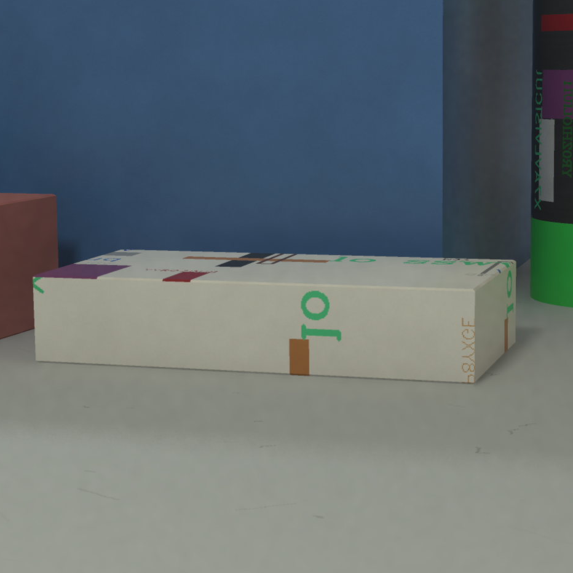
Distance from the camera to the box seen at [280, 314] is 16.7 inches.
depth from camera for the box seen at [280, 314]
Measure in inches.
16.7
